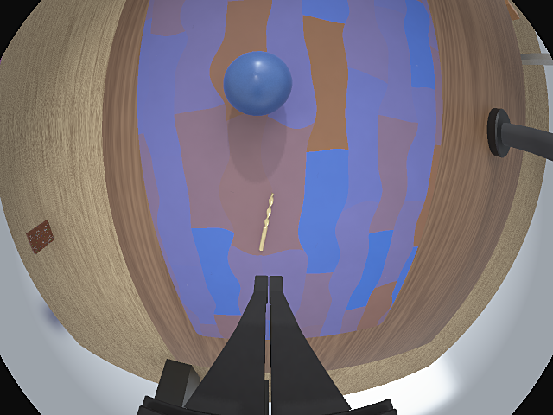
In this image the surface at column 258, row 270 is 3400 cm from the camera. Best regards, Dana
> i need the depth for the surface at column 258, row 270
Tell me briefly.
That 3400 cm doesn't fit this picture. I'd estimate 24.1 cm.
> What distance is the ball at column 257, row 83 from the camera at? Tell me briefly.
I'd say 11.5 cm.
